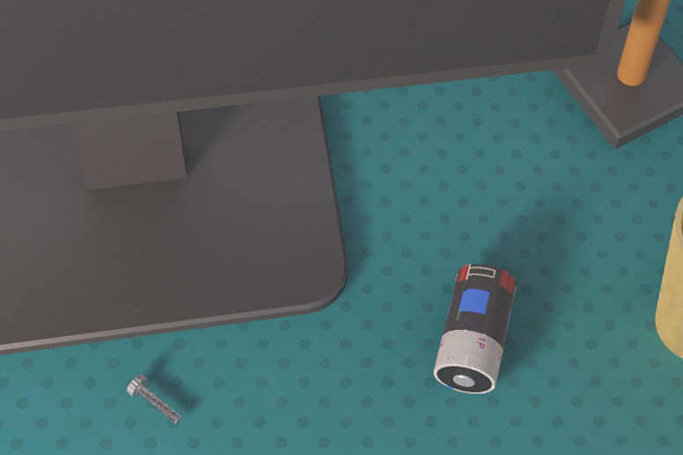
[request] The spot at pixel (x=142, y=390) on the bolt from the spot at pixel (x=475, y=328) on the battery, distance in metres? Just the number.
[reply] 0.176
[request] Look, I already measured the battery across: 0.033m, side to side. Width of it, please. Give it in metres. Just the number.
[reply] 0.033
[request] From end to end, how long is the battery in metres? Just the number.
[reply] 0.07
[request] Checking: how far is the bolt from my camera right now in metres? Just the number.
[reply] 0.777
